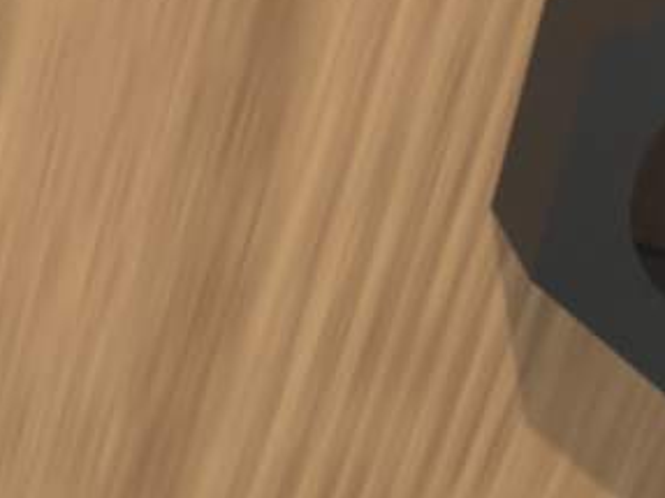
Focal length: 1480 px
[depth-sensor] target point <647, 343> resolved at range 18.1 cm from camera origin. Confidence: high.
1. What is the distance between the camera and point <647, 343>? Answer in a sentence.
It's 18.1 cm away.
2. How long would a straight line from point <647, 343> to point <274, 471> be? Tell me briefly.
6.1 cm
